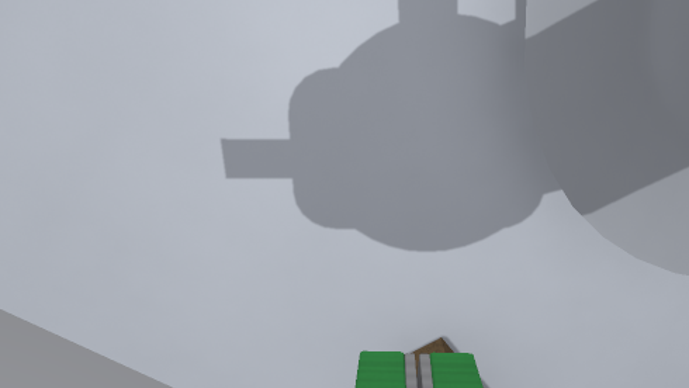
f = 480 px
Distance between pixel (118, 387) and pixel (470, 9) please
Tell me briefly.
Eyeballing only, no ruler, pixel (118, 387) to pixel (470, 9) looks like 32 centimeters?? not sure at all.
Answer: Close to 44.9 centimeters.
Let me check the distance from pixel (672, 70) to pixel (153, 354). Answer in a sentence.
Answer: That's roughly 25.1 centimeters.
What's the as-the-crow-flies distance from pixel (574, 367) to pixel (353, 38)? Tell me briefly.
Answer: Around 19.6 centimeters, point to point.
